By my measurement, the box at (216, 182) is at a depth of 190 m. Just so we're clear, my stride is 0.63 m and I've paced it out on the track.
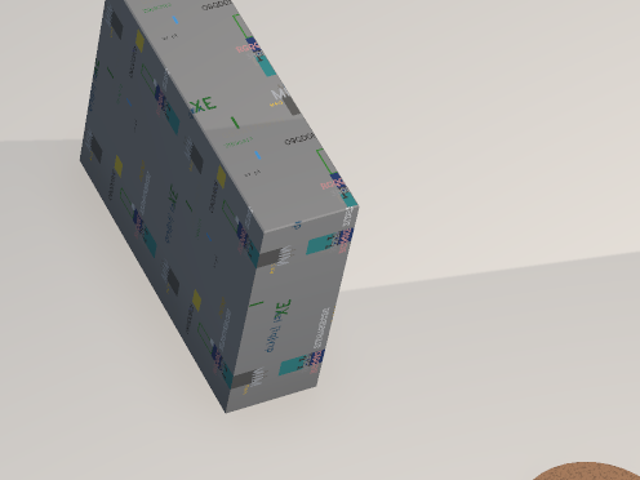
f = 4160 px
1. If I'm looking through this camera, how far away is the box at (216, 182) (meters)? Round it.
It looks closer to 2.2 m, so I'd double-check that 190 m.
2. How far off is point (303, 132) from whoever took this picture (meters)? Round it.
2.2 m
